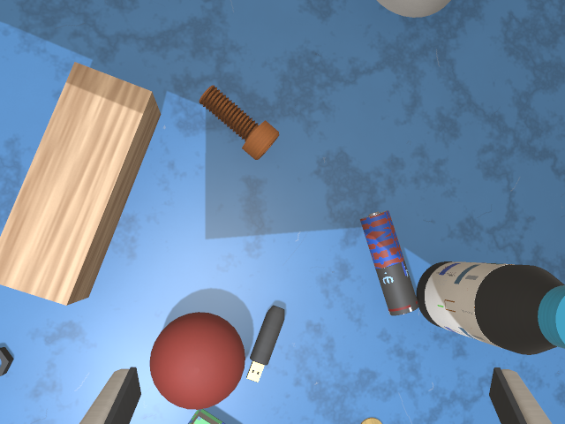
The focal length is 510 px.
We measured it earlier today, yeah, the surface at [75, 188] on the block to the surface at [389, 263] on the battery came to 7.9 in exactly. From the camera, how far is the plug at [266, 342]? 13.2 in
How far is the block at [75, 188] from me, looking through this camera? 11.4 in
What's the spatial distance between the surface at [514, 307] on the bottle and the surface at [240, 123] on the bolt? 7.9 in
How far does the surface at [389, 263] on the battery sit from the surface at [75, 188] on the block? 7.9 in
